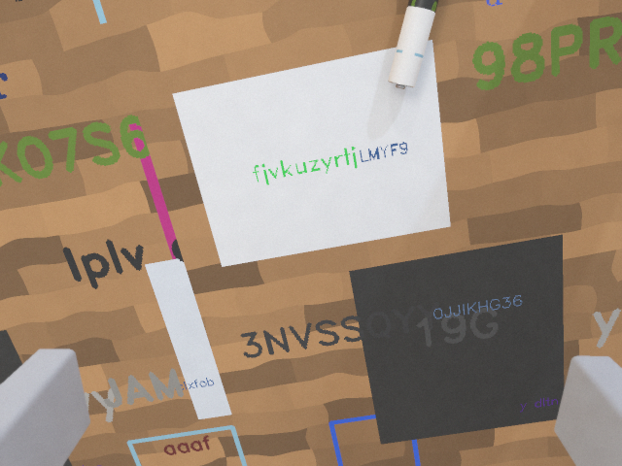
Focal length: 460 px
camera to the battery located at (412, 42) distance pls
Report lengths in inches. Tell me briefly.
6.5in.
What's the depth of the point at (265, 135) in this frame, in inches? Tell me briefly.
Roughly 7.4in.
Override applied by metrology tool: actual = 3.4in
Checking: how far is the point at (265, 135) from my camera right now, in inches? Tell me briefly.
3.4in.
